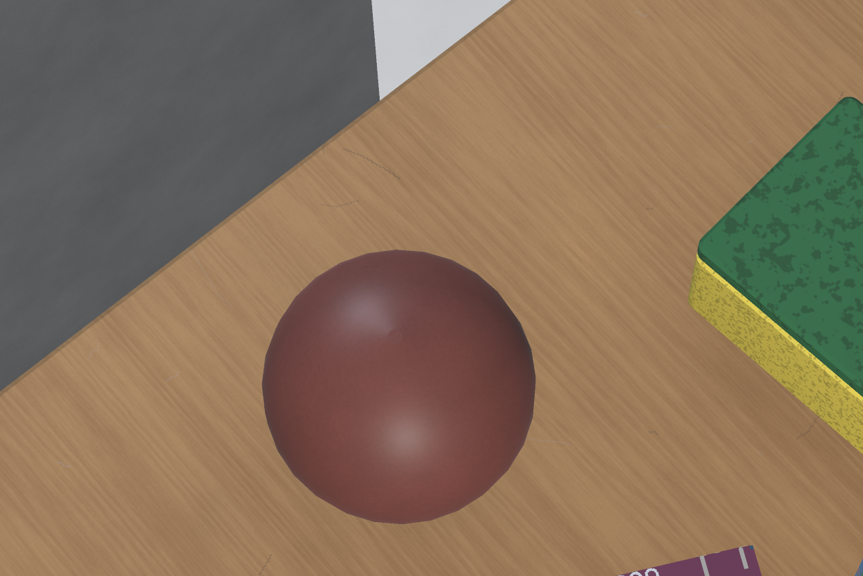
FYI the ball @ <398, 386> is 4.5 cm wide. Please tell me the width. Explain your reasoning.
Actual size = 4.5 cm (your figure)
Answer: 4.5 cm
